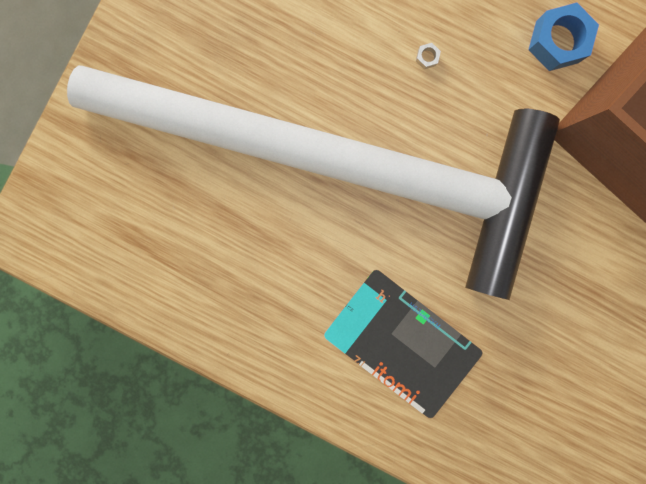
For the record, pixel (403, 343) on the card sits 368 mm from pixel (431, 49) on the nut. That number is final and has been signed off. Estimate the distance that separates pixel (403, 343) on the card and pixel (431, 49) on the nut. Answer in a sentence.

You said it's 368 mm.

